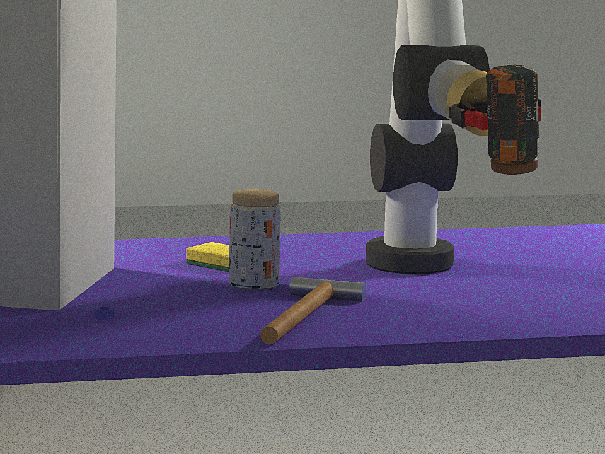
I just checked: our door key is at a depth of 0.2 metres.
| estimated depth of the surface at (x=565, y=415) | 5.4 metres. |
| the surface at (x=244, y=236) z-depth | 3.2 metres. |
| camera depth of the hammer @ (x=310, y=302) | 3 metres. |
